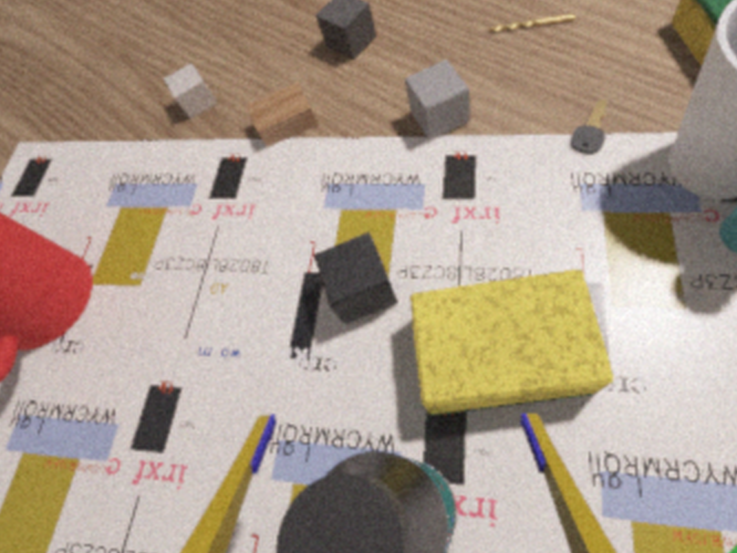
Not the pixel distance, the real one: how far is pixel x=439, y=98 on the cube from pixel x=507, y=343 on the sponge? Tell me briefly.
Just about 15.7 cm.

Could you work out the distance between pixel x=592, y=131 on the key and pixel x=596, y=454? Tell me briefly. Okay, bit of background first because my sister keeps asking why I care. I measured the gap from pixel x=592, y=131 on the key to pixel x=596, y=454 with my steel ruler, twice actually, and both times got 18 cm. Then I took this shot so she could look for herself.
Using the given value, 18 cm.

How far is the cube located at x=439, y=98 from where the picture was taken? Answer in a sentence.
It's 26.8 cm away.

